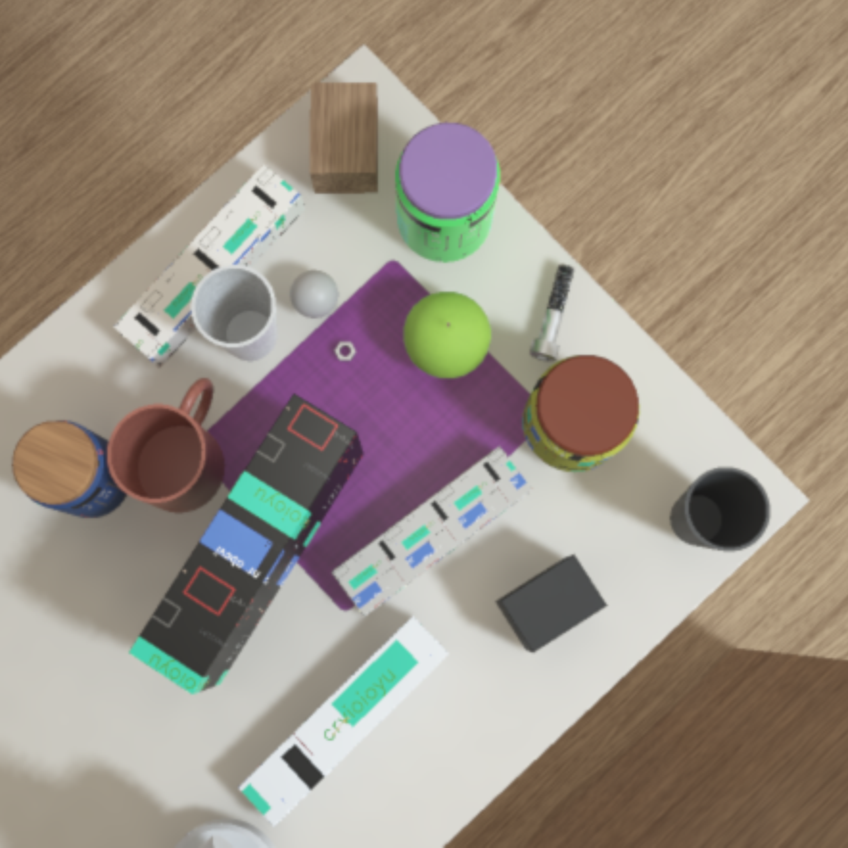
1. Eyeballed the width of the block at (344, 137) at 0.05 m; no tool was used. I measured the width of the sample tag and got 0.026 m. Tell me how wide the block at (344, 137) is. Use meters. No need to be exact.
0.06
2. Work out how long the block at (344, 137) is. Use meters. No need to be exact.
0.1
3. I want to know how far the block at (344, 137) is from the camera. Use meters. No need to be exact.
1.13
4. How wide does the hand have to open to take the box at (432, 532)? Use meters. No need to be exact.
0.05
